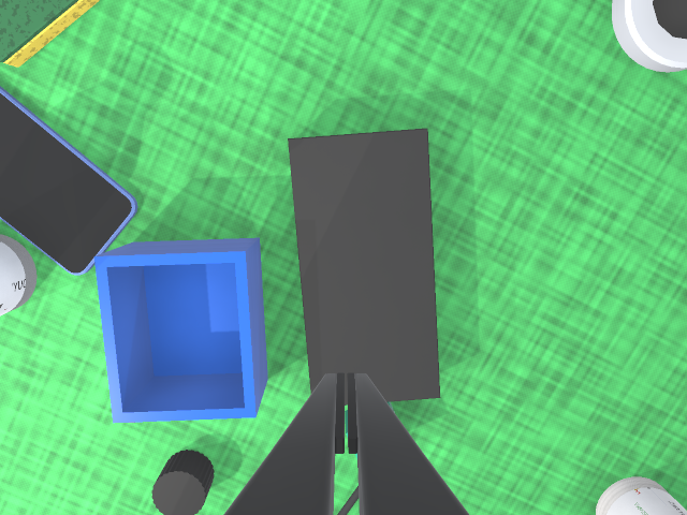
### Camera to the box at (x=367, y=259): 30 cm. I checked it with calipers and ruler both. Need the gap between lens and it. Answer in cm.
30 cm

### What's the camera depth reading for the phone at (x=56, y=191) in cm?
32 cm

